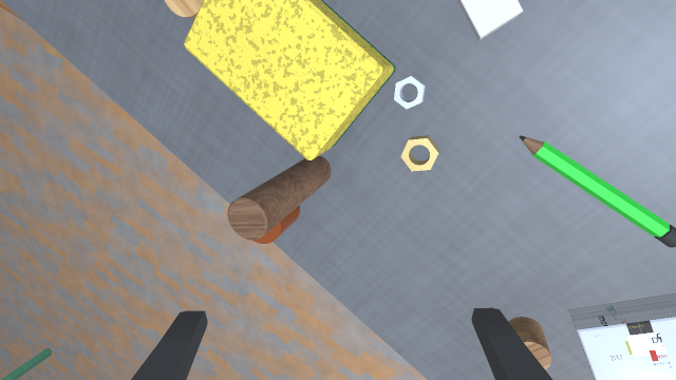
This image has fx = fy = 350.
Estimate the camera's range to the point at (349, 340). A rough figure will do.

44 inches

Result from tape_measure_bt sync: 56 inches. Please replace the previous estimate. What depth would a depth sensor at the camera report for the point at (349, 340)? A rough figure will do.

56 inches

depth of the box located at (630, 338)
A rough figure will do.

10 inches

